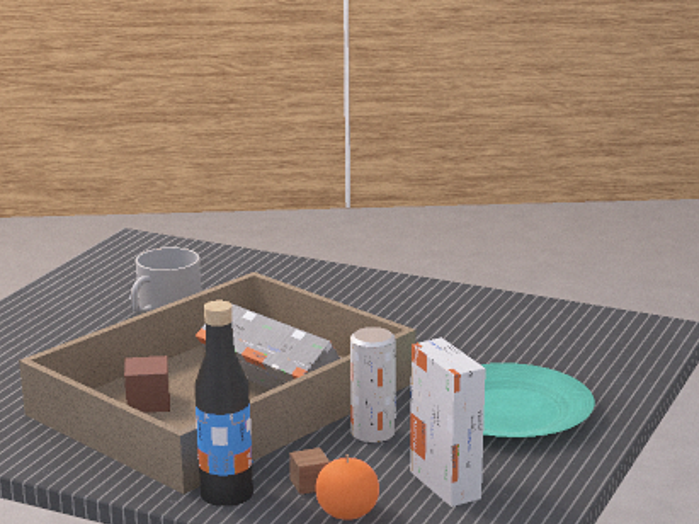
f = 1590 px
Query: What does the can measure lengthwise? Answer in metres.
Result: Around 0.14 metres
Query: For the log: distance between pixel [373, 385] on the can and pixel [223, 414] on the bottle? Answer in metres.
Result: Around 0.22 metres
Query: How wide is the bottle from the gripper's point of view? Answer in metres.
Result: Around 0.06 metres
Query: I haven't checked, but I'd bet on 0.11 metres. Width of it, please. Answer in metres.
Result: Around 0.06 metres
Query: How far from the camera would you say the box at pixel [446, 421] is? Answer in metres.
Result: Around 1.75 metres
